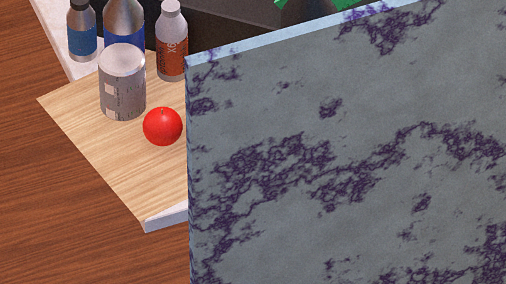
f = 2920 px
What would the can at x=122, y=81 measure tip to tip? approx. 0.13 m
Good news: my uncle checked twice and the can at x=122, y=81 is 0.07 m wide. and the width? 0.07 m
